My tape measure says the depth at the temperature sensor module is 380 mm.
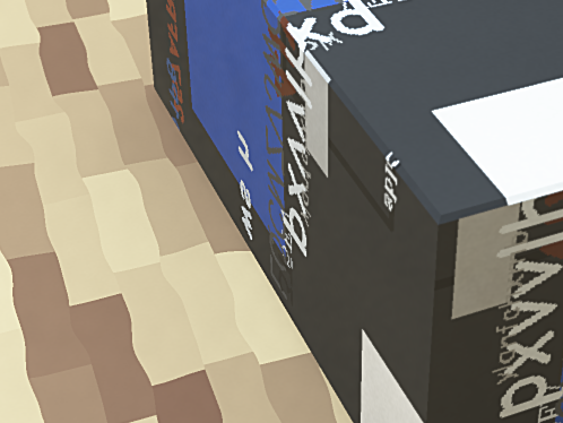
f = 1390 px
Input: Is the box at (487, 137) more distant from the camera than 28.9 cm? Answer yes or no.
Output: no
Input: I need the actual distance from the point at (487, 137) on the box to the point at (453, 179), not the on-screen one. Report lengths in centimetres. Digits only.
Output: 1.1
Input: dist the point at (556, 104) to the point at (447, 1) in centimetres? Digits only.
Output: 3.3
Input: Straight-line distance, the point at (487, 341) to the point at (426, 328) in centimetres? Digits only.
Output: 1
